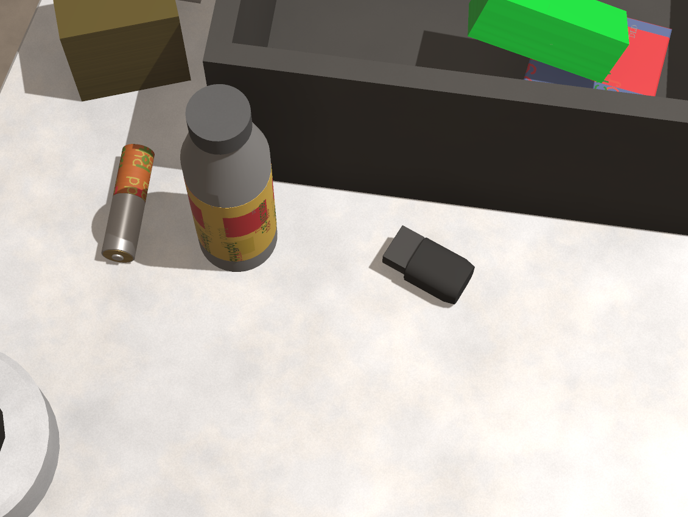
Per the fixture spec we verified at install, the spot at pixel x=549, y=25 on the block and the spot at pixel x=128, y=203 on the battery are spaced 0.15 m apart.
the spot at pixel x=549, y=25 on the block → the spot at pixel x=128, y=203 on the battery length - 0.15 m
